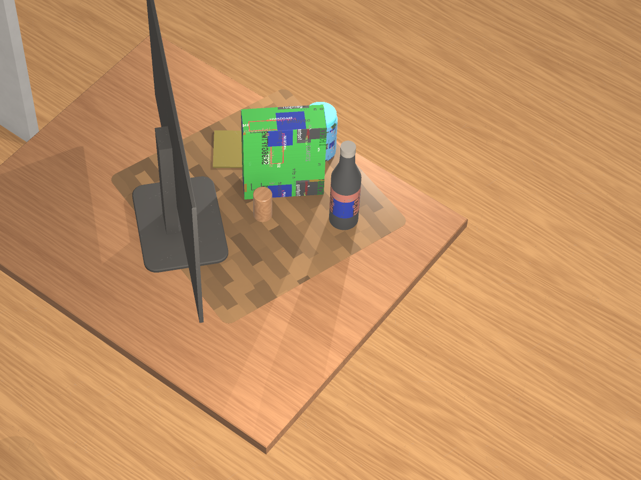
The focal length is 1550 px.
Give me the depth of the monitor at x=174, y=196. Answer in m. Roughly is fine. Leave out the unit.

3

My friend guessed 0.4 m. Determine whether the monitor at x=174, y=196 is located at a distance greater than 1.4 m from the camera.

Yes

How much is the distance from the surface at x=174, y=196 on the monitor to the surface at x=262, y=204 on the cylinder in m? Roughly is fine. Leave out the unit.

0.2

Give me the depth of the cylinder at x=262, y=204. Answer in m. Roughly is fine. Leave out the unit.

3.1

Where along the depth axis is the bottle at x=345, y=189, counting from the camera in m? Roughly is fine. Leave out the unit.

3

